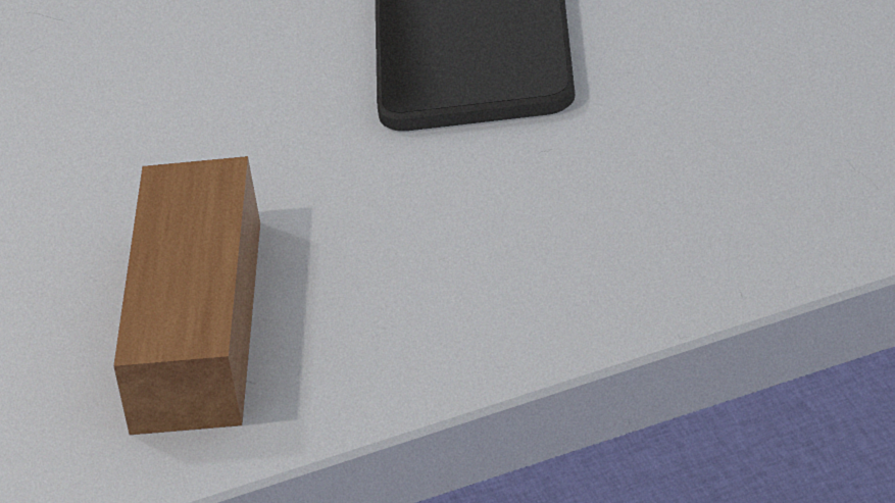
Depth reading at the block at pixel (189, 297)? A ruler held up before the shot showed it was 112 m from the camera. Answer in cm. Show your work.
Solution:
112 m can't be right, so I'll go by the picture.
True span ~ 4.5 cm
Opposite edges: (124, 290), (252, 301)
Span in the image = sqrt((252 - 124)**2 + (301 - 290)**2) = 128 px
Focal length ~ 3320 px
Depth = focal length * true span / span in the image = 3320 * 4.5 / 128 = 116.7 cm
